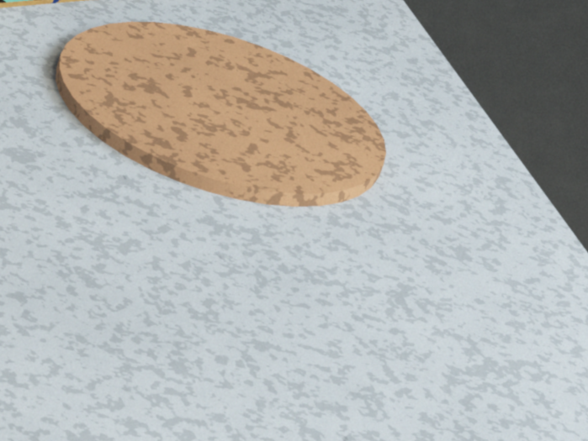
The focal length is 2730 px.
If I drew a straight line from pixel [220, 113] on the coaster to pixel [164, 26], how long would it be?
5 cm

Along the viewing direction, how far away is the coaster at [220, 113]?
74.6 cm

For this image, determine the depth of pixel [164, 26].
78.5 cm

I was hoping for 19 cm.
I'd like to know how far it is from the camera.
78.5 cm

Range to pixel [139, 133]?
72 cm

